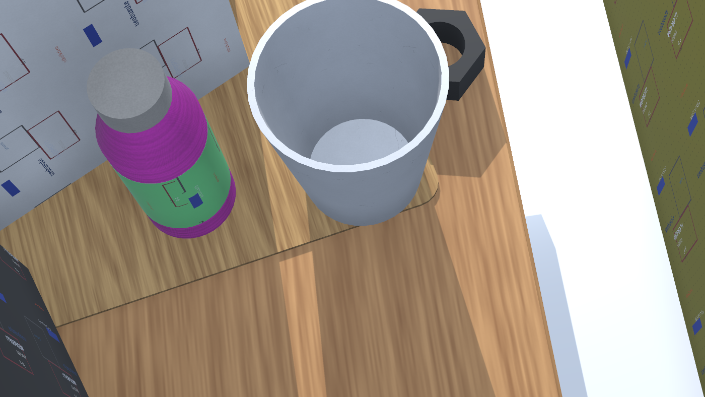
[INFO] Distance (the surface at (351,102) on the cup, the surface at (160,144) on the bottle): 11.5 centimetres
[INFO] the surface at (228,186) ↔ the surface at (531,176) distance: 79 centimetres
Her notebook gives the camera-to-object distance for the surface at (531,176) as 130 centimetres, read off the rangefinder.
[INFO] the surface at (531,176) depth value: 130 centimetres
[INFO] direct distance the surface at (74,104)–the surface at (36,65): 4.1 centimetres
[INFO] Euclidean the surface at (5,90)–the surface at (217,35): 11 centimetres
